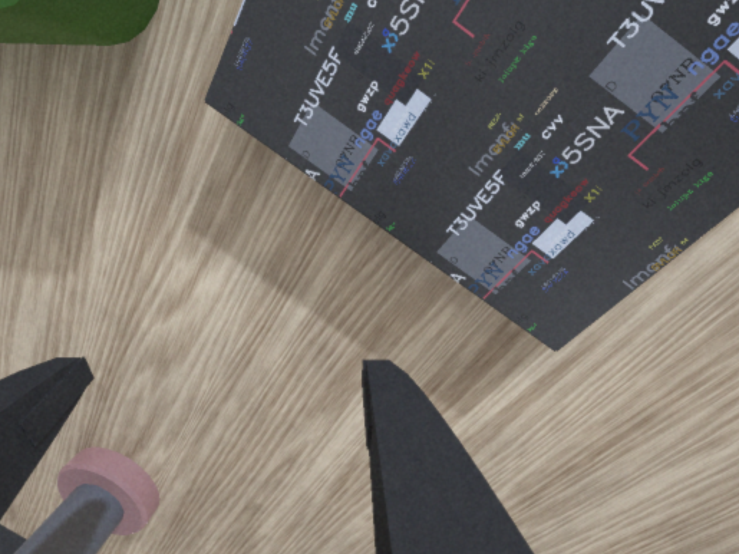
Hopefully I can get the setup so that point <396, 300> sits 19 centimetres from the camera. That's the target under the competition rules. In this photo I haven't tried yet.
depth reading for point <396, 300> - 20 centimetres.
